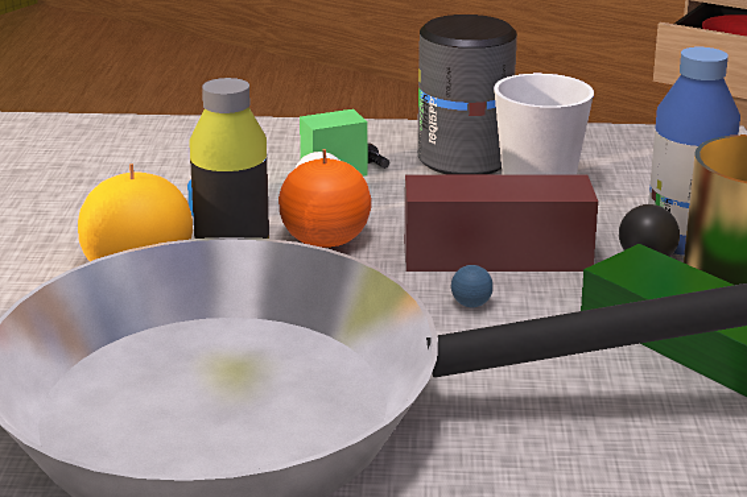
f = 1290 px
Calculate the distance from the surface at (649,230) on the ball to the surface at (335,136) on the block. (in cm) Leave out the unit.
25.3
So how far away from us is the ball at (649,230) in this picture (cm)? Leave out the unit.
83.9
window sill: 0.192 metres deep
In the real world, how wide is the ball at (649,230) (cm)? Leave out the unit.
3.7
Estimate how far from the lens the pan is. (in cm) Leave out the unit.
73.2
